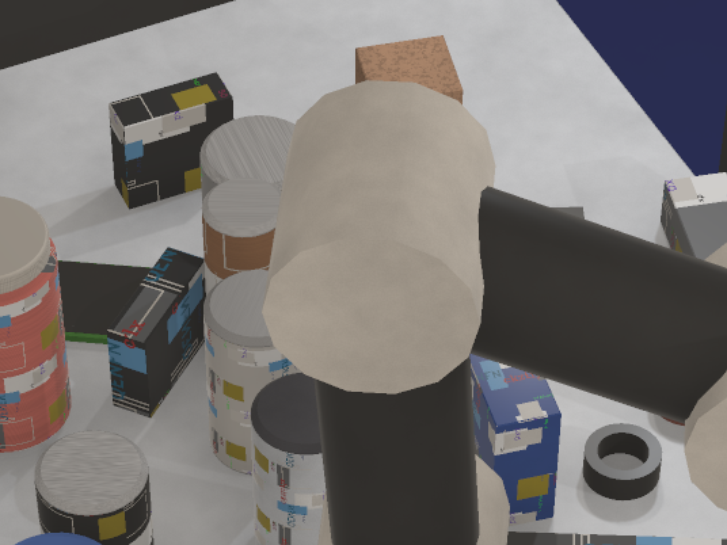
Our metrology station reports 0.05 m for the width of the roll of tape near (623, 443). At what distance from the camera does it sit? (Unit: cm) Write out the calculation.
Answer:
True size = 5.0 cm (your figure)
Endpoints: (583, 461), (661, 461)
Size in pixels = 661 - 583 = 78 px
Focal length: about 3050 px
Depth = focal length * true size / size in pixels = 3050 * 5.0 / 78 = 195.5 cm
